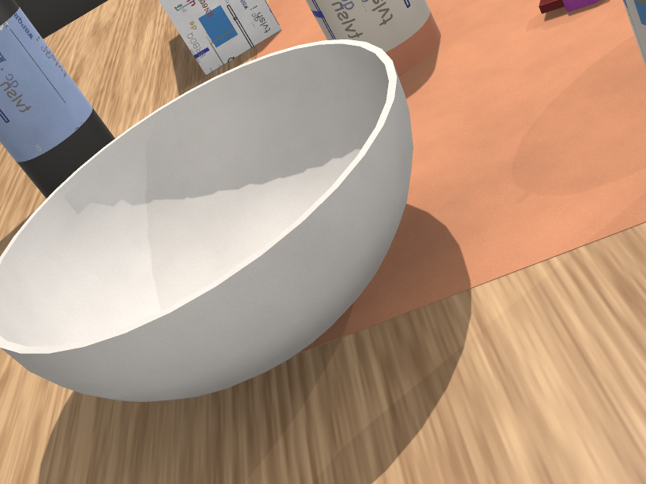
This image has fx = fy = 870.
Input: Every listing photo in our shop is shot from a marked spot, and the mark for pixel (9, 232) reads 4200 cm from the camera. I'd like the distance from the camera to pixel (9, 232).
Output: That 4200 cm doesn't fit this picture. I'd estimate 57.8 cm.
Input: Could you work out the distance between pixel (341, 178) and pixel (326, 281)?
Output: approx. 3.2 cm
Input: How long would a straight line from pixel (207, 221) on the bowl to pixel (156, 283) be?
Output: approx. 3.8 cm
